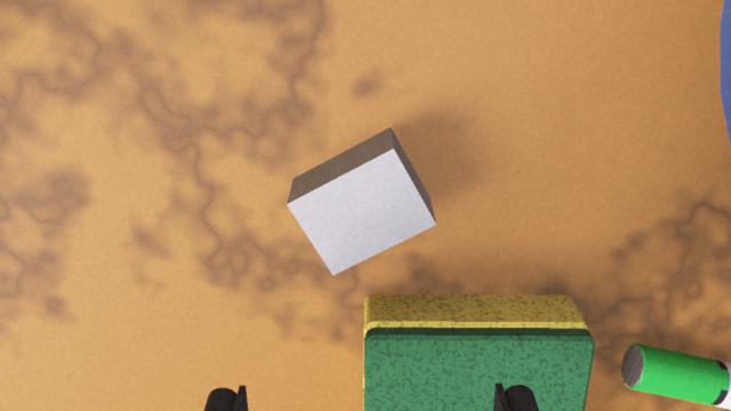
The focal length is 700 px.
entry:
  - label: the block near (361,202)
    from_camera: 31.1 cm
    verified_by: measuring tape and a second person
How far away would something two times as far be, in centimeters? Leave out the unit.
62.2
